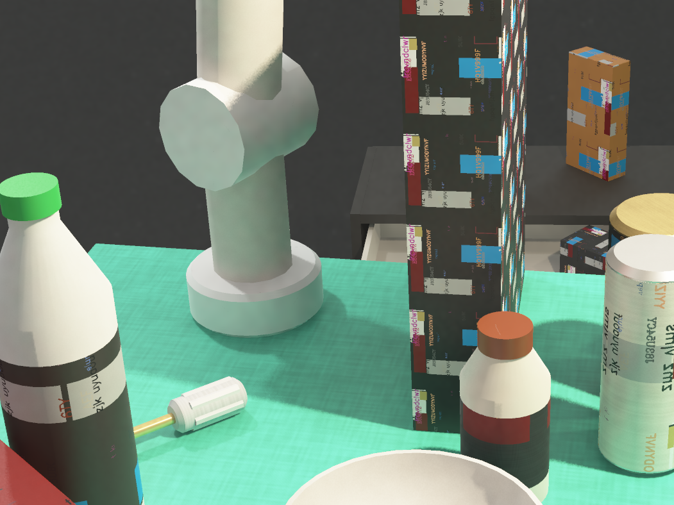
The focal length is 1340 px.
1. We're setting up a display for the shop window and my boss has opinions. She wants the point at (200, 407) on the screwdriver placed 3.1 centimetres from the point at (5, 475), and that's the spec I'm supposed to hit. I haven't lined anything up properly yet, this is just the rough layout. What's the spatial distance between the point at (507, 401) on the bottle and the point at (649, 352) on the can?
8.6 centimetres
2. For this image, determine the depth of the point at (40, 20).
475.1 centimetres
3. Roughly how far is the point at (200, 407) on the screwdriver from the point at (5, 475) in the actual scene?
18.9 centimetres
